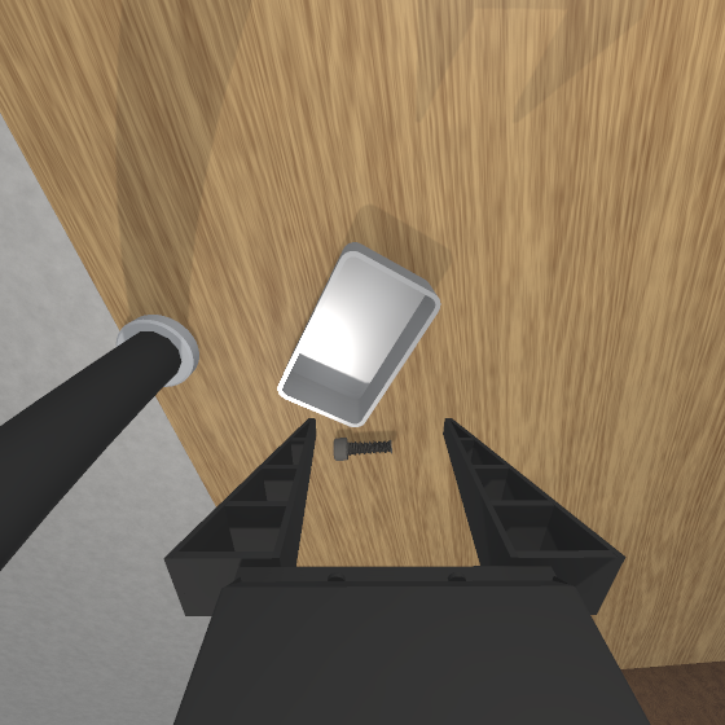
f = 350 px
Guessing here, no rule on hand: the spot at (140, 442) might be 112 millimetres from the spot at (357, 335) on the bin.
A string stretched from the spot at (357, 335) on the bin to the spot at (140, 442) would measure 1575 millimetres.
